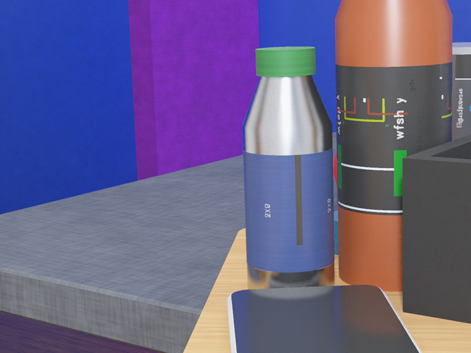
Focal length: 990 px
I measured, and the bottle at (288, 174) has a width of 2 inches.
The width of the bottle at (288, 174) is 2 inches.
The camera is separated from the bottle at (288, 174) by 22 inches.
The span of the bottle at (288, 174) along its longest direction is 5 inches.
